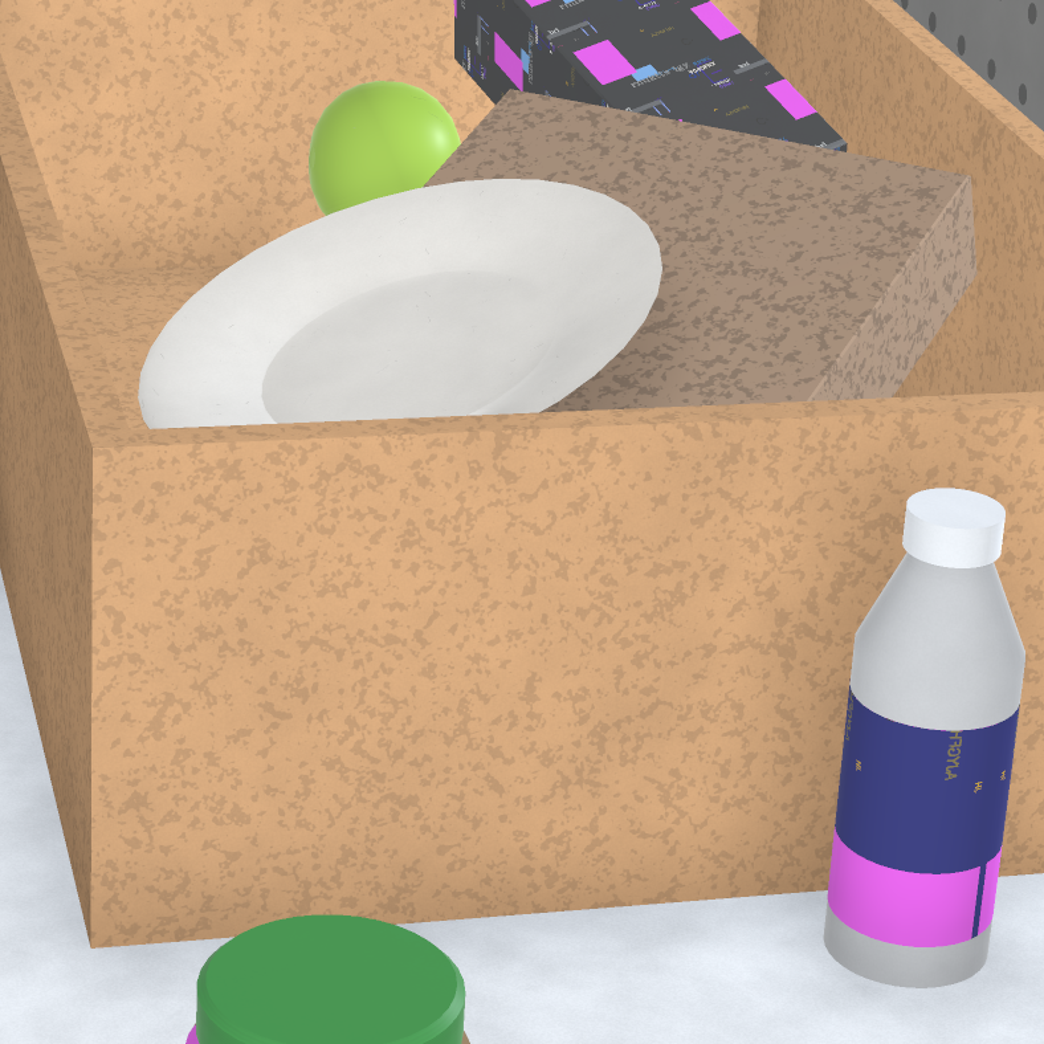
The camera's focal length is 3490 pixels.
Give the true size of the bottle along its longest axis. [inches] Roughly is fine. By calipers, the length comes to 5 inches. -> 5 inches
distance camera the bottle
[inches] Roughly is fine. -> About 33 inches
